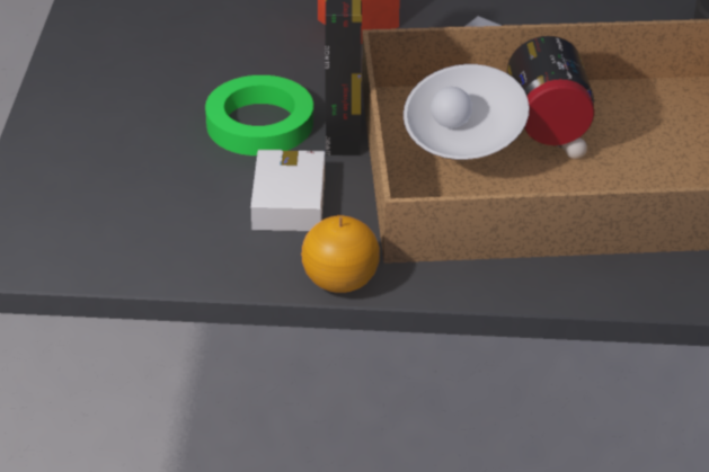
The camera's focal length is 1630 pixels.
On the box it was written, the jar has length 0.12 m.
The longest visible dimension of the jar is 0.12 m.
